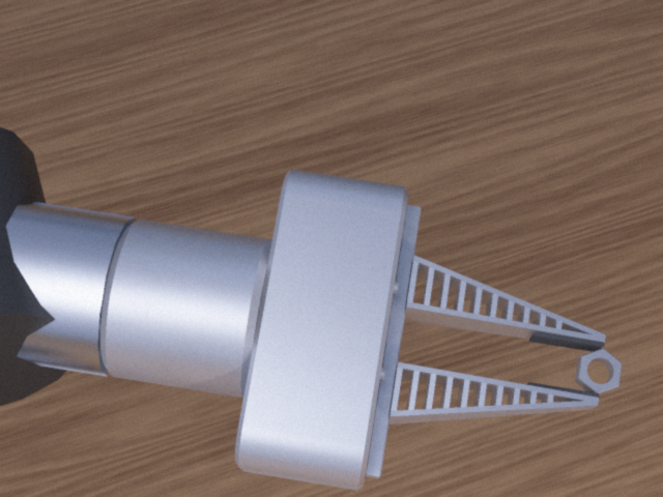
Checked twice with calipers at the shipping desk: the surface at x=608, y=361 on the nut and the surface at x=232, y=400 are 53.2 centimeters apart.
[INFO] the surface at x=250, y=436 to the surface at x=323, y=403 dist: 4.2 centimeters
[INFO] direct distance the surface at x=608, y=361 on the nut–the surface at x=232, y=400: 53.2 centimeters
